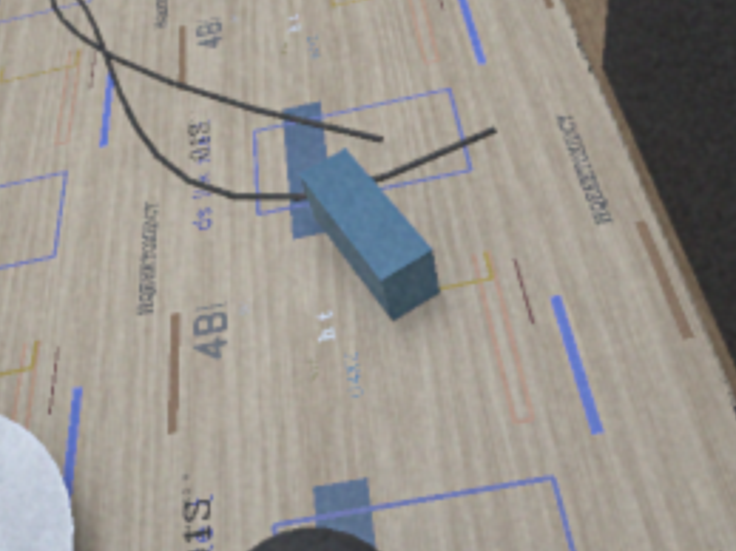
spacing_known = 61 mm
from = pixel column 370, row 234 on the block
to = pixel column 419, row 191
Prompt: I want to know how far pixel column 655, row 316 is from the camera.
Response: 328 mm

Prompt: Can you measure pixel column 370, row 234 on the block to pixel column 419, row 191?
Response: 61 mm

